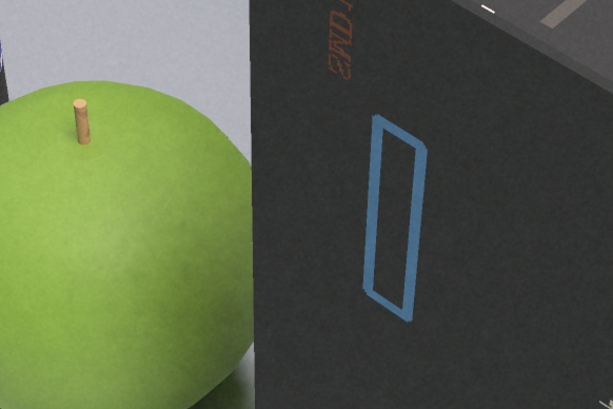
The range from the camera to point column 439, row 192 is 22.8 cm.
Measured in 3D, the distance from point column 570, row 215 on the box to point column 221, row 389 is 19.9 cm.
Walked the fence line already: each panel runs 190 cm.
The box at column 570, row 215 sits 21.3 cm from the camera.
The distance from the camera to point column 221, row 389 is 40.1 cm.
